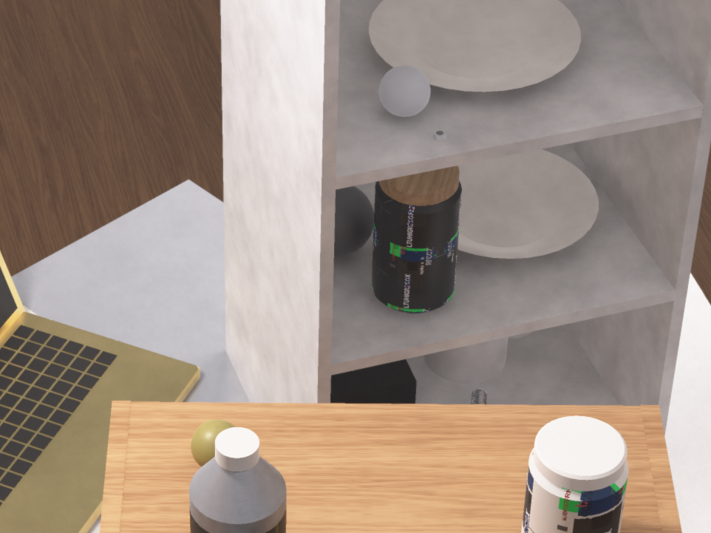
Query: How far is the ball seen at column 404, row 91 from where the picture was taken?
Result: Approximately 6 ft
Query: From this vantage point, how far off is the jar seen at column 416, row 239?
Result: Approximately 6.3 ft
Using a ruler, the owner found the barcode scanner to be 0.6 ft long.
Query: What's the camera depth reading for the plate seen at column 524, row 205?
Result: Approximately 6.9 ft
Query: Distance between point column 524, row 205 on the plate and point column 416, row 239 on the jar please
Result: Approximately 0.7 ft
